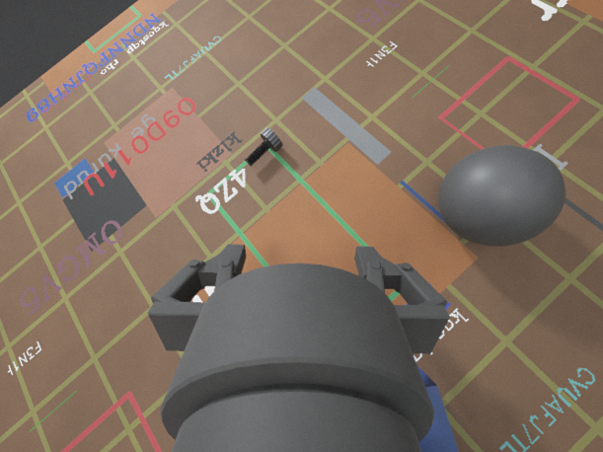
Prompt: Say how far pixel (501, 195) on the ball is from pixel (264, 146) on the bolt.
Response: Approximately 0.16 m

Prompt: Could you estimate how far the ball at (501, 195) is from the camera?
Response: Approximately 0.123 m

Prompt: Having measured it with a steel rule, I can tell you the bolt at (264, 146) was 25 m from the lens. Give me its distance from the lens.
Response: Roughly 0.201 m. The 25 m figure must have the wrong number or unit.

